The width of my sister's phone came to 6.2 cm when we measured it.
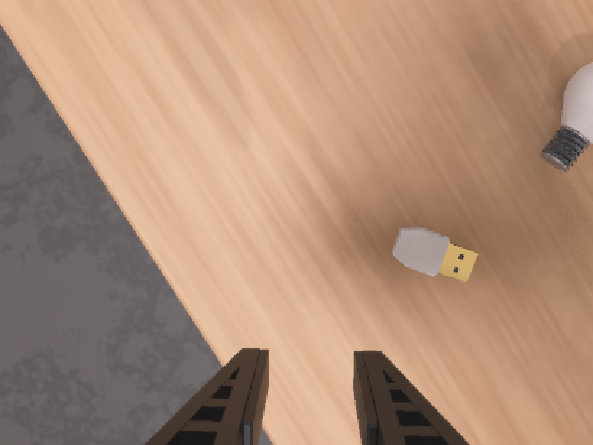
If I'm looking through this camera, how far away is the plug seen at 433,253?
Its depth is about 22 cm.
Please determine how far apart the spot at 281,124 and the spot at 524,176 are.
The distance is about 9.4 cm.
